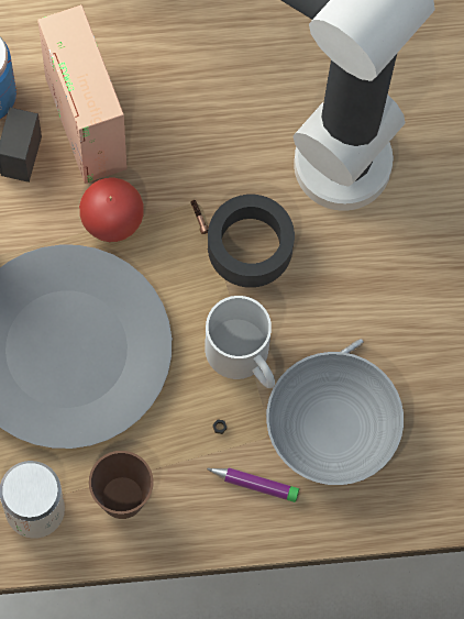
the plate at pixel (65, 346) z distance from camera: 3.1 metres
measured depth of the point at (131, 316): 3.11 metres
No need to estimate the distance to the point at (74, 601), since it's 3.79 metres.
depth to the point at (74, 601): 3.79 metres
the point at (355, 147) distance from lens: 3.04 metres
